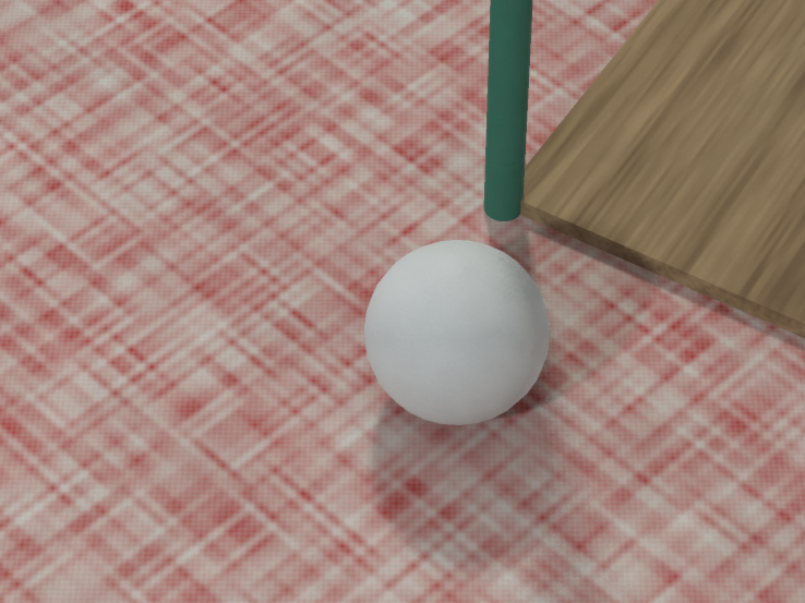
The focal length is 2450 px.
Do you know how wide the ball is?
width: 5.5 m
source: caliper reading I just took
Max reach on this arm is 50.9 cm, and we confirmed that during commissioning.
5.5 m can't be right. It looks like about 5.5 cm.
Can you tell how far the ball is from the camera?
Depth: 72.1 cm.
